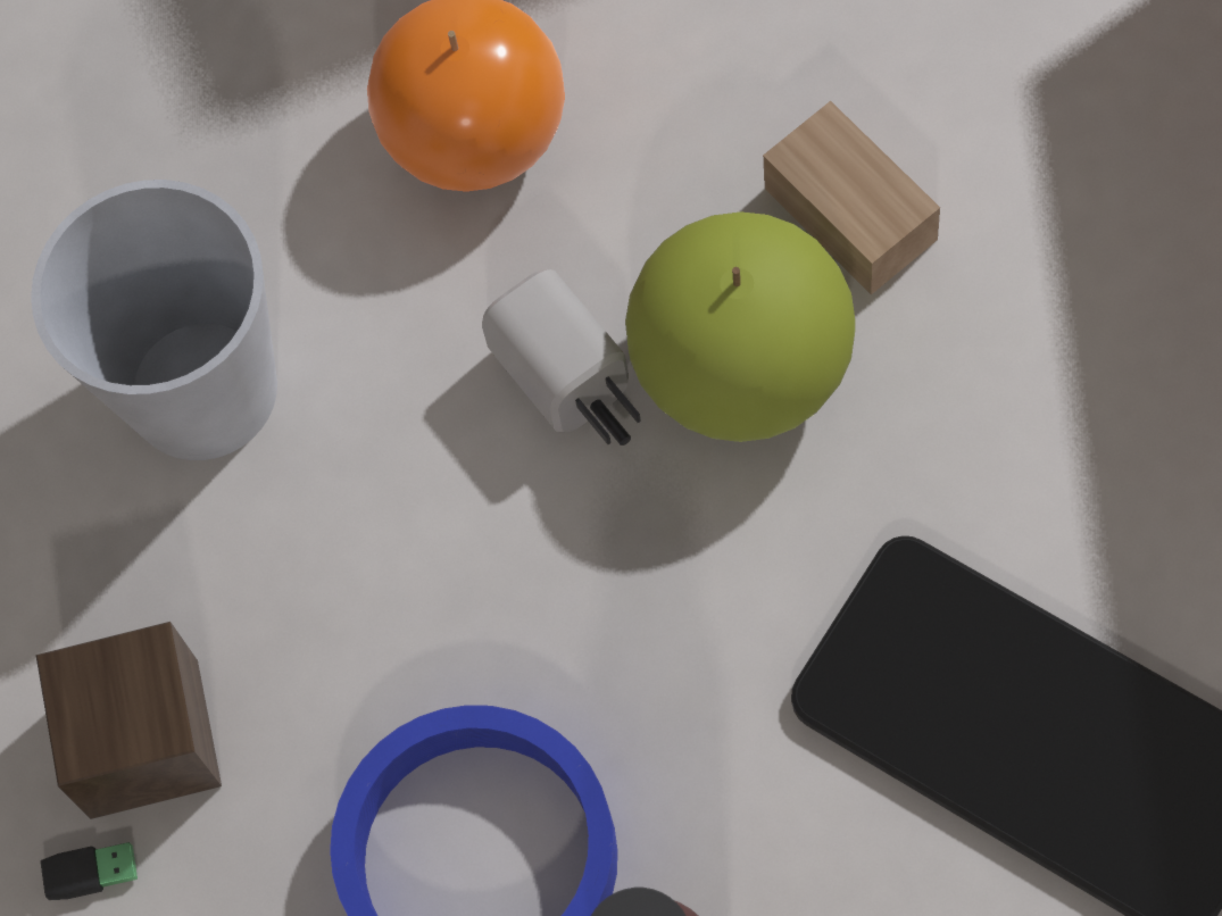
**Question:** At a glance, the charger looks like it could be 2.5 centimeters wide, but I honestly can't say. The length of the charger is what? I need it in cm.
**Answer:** 6.6 centimeters, roughly.

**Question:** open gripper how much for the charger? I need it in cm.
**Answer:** Close to 3.5 centimeters.

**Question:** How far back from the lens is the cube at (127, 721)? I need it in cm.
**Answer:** The depth is 92.6 centimeters.

